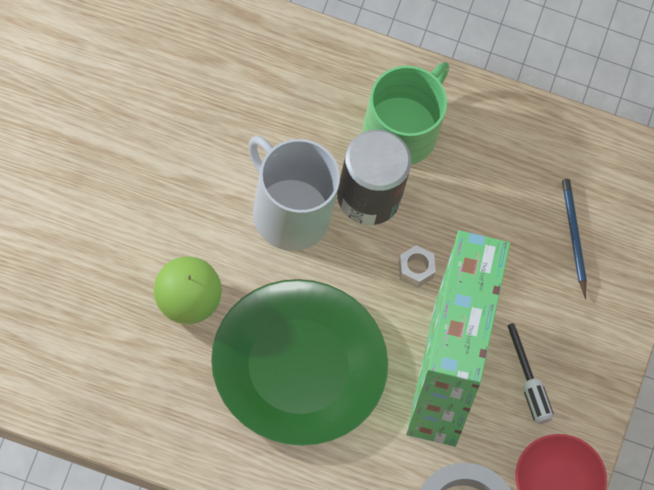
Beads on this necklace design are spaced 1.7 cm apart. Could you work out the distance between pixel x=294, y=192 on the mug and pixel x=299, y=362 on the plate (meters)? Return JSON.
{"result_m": 0.21}
